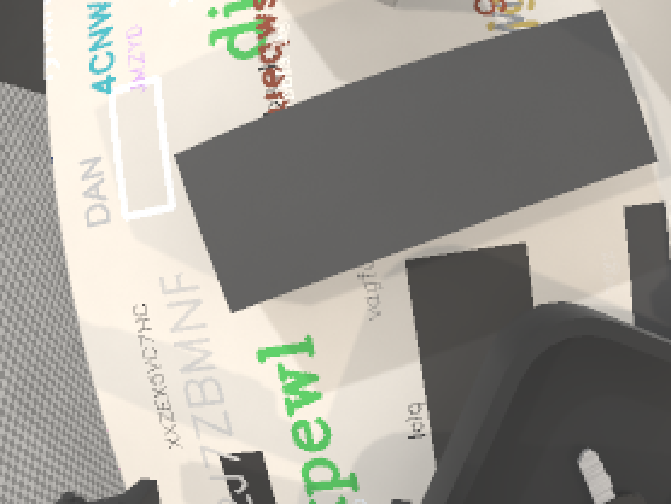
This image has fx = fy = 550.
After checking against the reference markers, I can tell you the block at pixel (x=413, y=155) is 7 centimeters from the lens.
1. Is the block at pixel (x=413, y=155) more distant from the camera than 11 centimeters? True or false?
false
